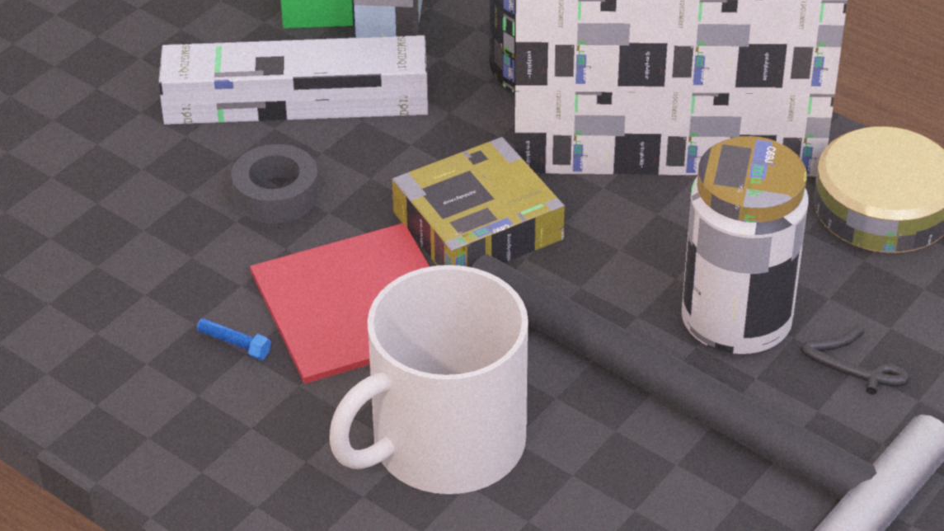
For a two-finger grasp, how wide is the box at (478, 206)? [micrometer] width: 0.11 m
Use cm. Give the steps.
Actual span = 11.0 cm (given)
Answer: 11.0 cm
